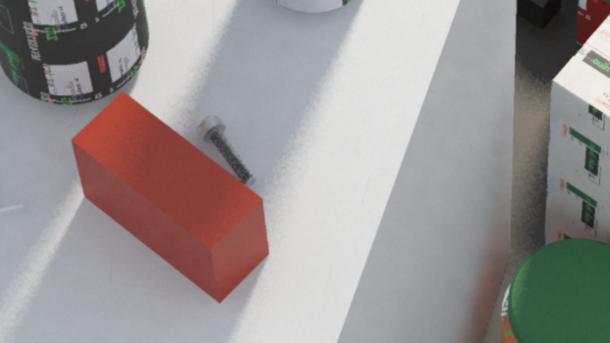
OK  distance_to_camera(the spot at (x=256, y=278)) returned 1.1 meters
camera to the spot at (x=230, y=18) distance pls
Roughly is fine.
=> approx. 1.2 meters
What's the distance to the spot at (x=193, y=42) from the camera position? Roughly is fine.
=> approx. 1.2 meters
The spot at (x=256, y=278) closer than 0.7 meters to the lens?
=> no
